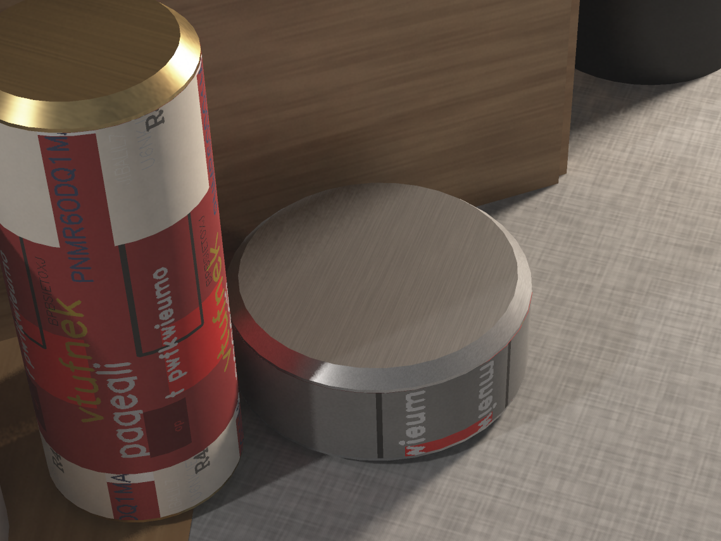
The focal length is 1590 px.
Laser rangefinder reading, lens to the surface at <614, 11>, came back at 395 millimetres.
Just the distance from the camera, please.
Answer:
No need to estimate: it's 395 millimetres.
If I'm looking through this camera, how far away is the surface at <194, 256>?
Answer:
266 millimetres.
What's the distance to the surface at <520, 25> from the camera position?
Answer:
It's 343 millimetres away.
